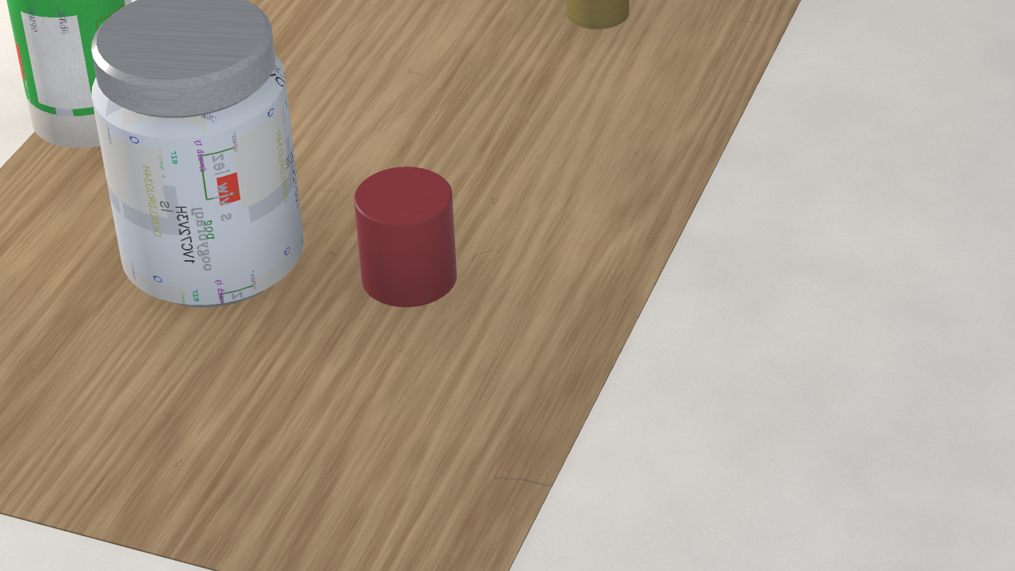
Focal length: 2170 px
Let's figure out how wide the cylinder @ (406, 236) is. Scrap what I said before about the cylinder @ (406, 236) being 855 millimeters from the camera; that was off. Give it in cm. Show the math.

Depth ≈ 75.4 cm
Edge pixels: (358, 239), (454, 234)
Size in pixels = √((454 − 358)² + (239 − 234)²) = 96 px
Physical size = depth × size in pixels ÷ focal length = 75.4 × 96 ÷ 2170 = 3.3 cm
